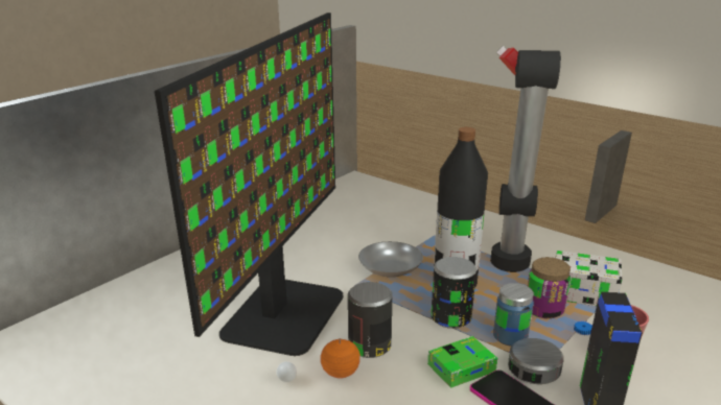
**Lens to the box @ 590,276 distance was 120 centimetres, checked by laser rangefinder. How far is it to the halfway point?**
Going by the figure you gave, it's 60 centimetres.

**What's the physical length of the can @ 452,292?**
12.4 centimetres.

